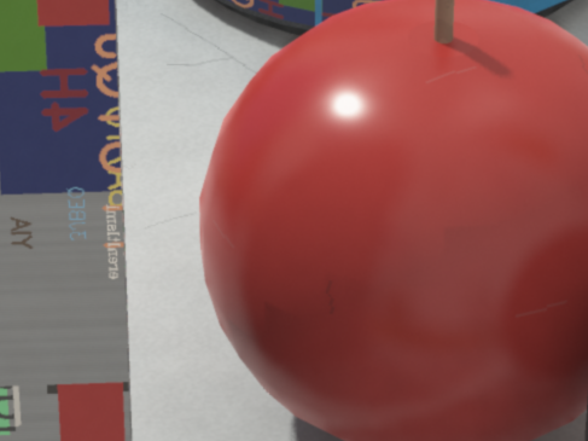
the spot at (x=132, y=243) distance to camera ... 0.477 meters.
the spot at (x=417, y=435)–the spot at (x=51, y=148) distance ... 0.1 meters.
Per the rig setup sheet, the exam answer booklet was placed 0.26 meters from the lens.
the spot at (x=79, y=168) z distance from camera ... 0.329 meters.
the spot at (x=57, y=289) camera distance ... 0.338 meters.
